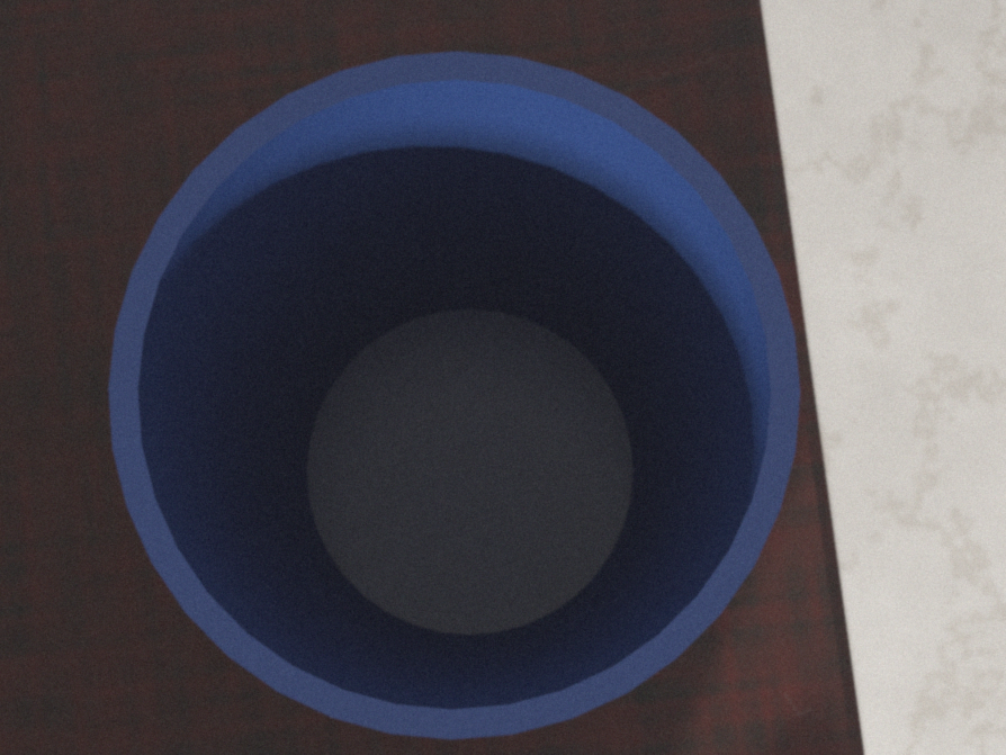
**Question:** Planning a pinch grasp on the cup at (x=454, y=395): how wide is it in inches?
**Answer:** About 2.8 in

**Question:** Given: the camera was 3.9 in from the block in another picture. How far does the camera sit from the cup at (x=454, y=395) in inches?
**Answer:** About 17.1 in

